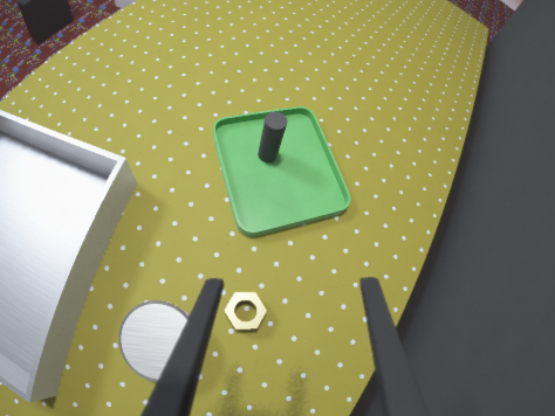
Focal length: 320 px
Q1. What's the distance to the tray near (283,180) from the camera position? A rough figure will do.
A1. 0.41 m.

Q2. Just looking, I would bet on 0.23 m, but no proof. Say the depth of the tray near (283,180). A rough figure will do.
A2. 0.41 m.

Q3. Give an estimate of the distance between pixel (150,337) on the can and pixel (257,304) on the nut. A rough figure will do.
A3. 0.12 m.

